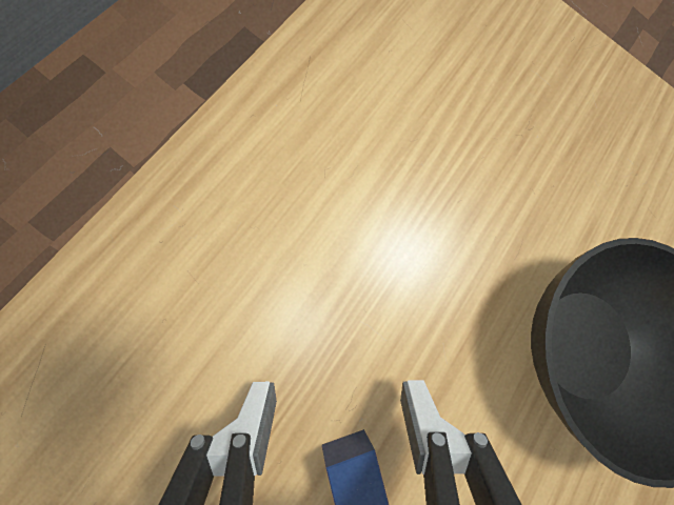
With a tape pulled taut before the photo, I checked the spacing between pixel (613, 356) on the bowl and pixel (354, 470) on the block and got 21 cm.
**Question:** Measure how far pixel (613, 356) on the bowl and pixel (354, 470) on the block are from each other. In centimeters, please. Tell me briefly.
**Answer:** Straight line: 21 cm.

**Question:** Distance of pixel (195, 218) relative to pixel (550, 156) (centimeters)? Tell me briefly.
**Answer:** 28 cm

